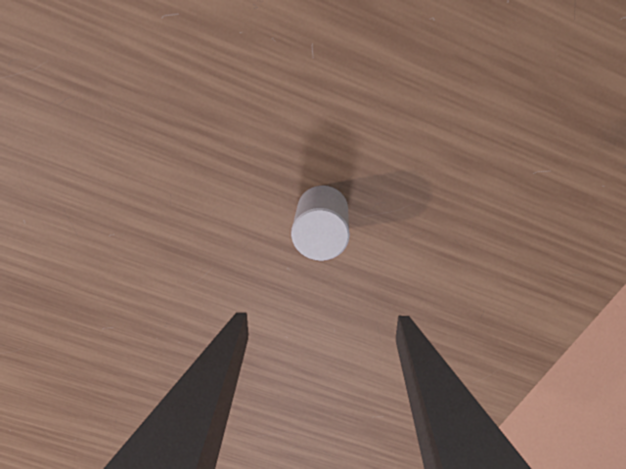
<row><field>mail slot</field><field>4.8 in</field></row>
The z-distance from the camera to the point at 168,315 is 11.2 in.
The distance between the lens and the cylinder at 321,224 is 8.1 in.
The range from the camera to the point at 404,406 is 12.2 in.
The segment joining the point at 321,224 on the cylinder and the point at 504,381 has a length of 7.7 in.
